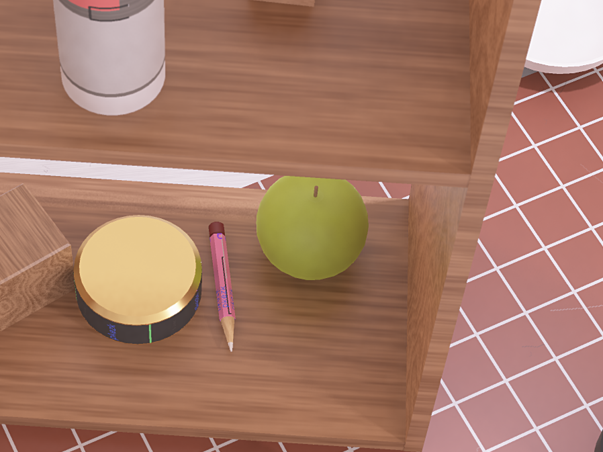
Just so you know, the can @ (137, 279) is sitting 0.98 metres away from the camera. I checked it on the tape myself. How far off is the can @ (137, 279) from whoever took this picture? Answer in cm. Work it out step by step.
Depth = 98.0 cm (from the question)
There's nothing to calculate: the depth is 98.0 cm.
